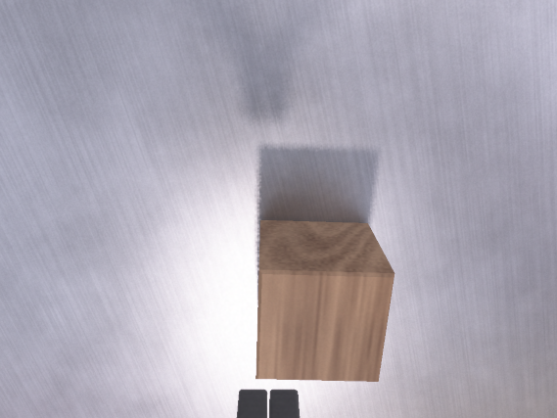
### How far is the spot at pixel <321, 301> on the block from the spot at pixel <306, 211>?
approx. 5.9 cm

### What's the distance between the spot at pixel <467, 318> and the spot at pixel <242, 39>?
approx. 19.3 cm

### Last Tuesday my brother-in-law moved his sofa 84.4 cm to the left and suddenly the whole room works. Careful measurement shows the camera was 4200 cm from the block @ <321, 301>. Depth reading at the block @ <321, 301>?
I think there's been a mix-up: it looks like 19.2 cm, not 4200 cm.

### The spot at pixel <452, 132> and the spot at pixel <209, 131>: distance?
approx. 11.7 cm

